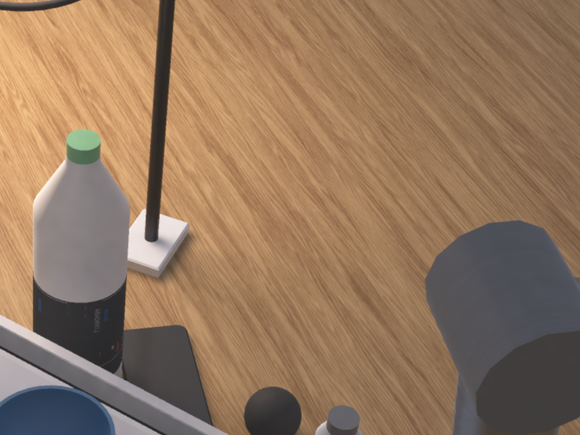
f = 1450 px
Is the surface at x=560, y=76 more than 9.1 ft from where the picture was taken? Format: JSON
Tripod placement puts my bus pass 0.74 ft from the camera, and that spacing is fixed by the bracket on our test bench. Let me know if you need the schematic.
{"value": false}
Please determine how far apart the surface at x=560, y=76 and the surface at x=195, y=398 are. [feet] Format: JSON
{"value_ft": 2.6}
